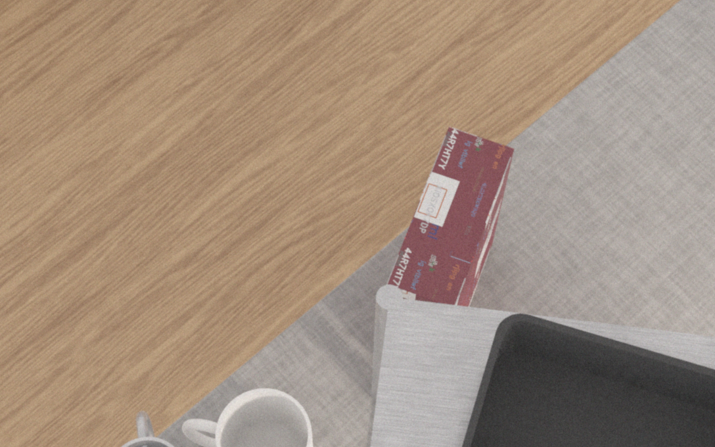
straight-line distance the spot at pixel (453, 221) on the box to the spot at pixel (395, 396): 0.18 metres
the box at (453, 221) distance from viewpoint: 1.279 metres
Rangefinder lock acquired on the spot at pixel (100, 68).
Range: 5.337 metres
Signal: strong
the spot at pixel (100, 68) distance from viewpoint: 5.337 metres
